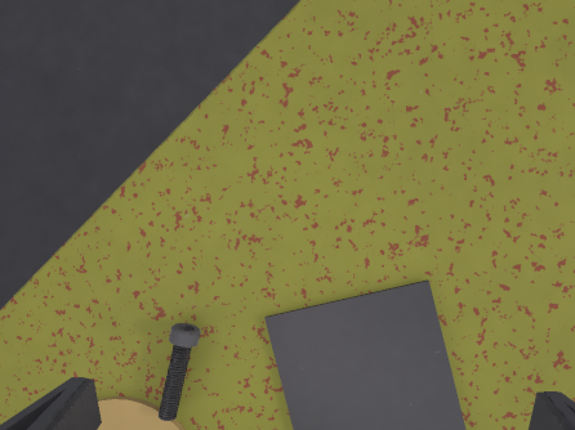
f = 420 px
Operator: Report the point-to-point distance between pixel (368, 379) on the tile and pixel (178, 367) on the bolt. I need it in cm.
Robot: 10 centimeters
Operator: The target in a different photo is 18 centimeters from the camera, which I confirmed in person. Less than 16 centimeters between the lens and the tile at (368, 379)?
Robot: no
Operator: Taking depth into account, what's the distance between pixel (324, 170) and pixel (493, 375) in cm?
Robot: 14 centimeters
